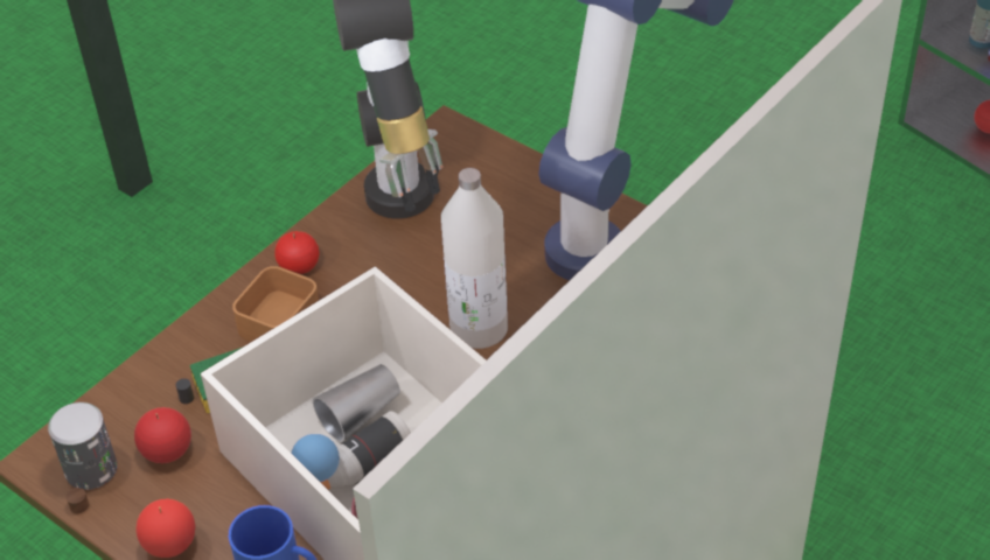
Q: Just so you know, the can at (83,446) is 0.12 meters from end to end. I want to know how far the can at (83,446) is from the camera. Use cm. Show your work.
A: True span ≈ 12.0 cm (your figure)
Edge pixels: (69, 405), (96, 486)
Apparent span = sqrt((96 - 69)^2 + (486 - 405)^2) = 85 px
Focal length ≈ 1600 px
Depth = focal length * true span / apparent span = 1600 * 12.0 / 85 = 225.9 cm
